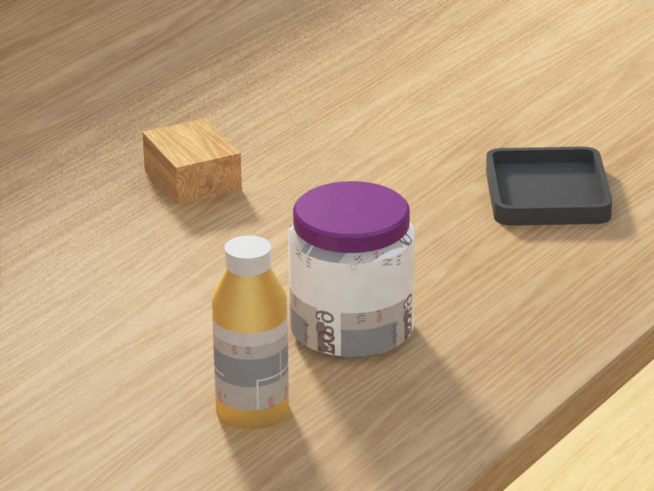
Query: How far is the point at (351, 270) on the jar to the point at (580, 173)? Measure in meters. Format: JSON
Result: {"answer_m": 0.34}
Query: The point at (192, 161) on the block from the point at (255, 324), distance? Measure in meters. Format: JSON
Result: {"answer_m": 0.33}
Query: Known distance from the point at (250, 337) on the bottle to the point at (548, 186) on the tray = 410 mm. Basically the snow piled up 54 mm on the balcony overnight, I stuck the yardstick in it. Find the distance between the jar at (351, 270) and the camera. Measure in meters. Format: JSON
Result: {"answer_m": 1.63}
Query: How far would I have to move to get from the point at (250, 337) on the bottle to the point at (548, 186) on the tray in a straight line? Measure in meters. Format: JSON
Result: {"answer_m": 0.41}
